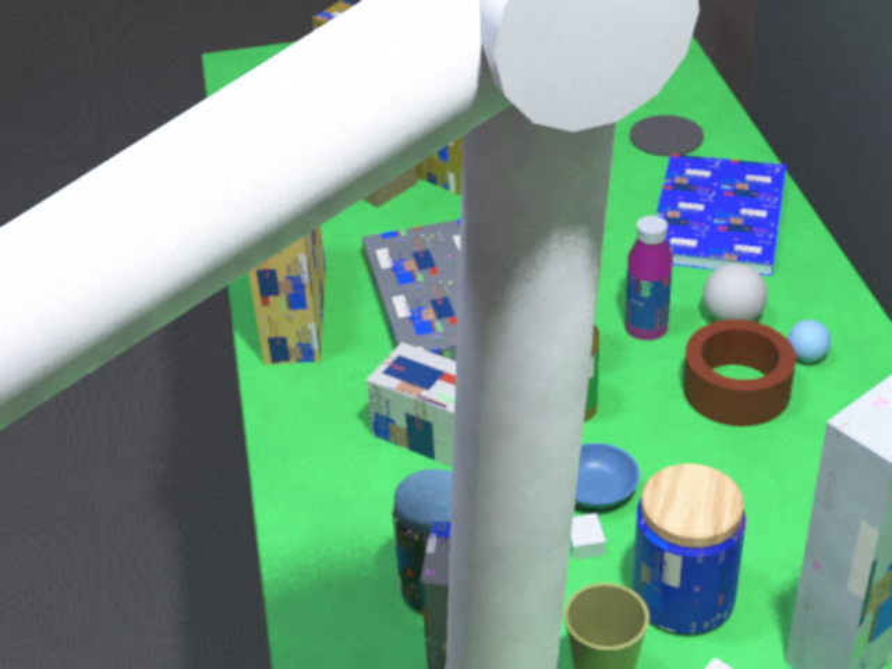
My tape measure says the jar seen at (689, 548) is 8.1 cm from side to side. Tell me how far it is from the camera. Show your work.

True span: about 8.1 cm (given)
Edges: (634, 545), (741, 552)
Apparent span = sqrt((741 - 634)^2 + (552 - 545)^2) = 107 px
Focal length: about 1410 px
Distance from the camera = focal length * true span / apparent span = 1410 * 8.1 / 107 = 106.7 cm
